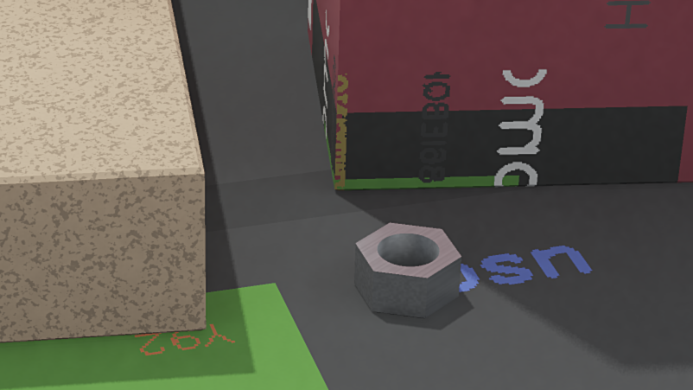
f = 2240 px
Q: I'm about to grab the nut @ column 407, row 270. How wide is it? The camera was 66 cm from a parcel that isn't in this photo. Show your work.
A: Distance ≈ 38.4 cm
Edges: (355, 264), (459, 277)
Size in pixels = √((459 − 355)² + (277 − 264)²) = 105 px
True size = distance × size in pixels / focal length = 38.4 × 105 / 2240 = 1.8 cm
